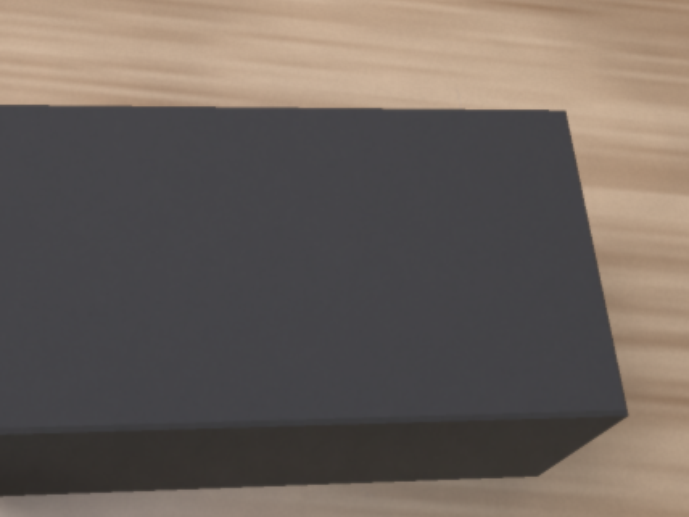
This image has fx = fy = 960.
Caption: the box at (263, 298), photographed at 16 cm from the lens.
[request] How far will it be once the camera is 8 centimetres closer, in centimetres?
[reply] 8 centimetres
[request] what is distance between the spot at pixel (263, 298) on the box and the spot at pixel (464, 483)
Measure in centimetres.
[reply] 7 centimetres
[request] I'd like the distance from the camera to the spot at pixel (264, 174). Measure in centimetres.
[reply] 17 centimetres
